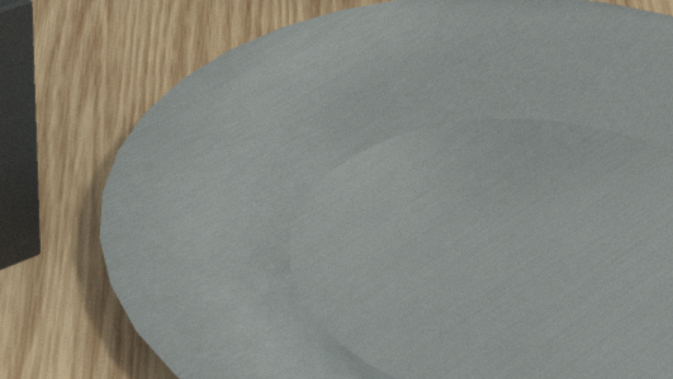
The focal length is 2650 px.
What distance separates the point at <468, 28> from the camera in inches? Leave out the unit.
28.5
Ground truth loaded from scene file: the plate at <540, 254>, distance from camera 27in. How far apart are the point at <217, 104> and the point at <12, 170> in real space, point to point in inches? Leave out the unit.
3
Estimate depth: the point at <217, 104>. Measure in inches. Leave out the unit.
28.4
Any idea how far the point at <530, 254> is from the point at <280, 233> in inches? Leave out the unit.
2.6
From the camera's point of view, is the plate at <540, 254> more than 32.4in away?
no
